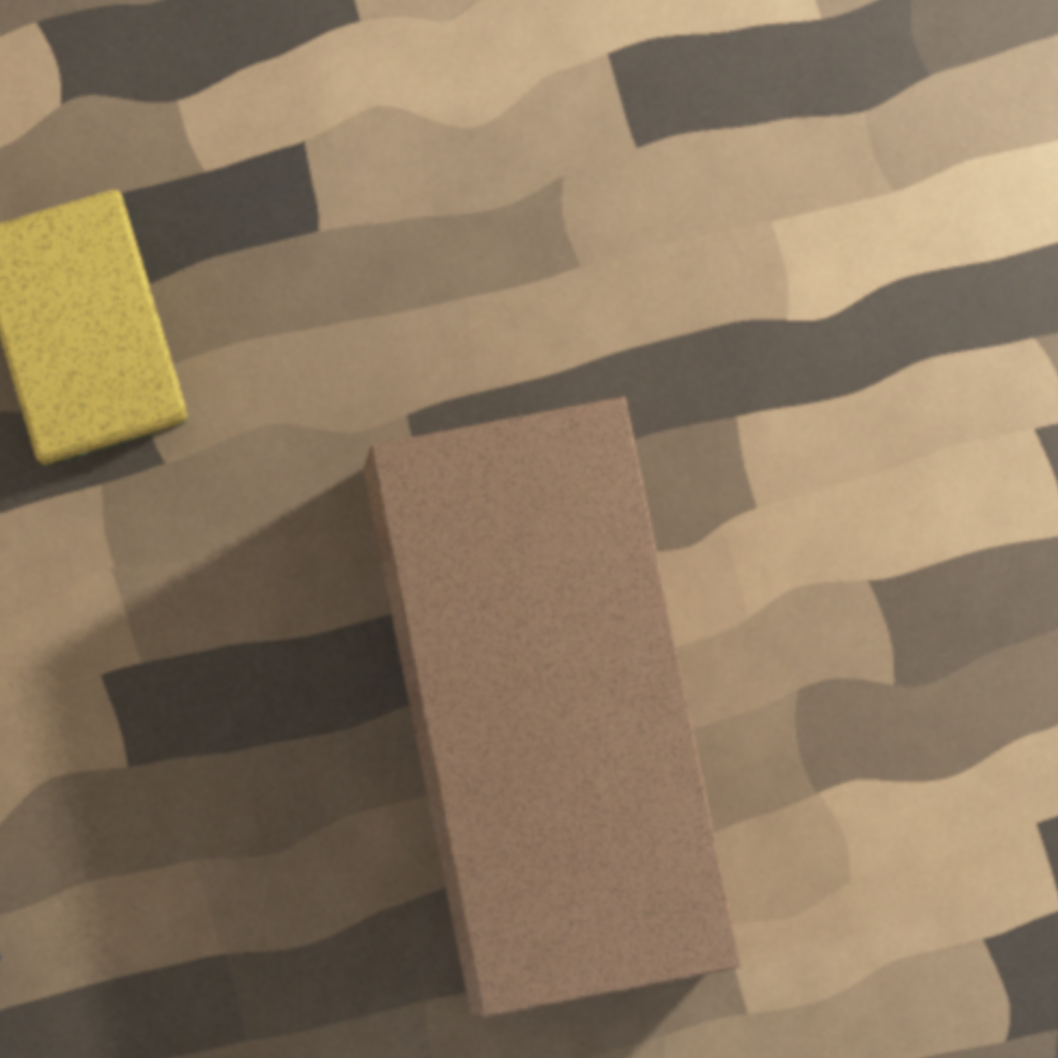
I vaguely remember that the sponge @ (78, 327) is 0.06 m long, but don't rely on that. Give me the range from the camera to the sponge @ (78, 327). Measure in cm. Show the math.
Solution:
Actual size: about 9.6 cm
Edge pixels: (43, 210), (114, 444)
Apparent size = sqrt((114 - 43)^2 + (444 - 210)^2) = 245 px
Focal length: about 3980 px
Depth = focal length * actual size / apparent size = 3980 * 9.6 / 245 = 156.0 cm
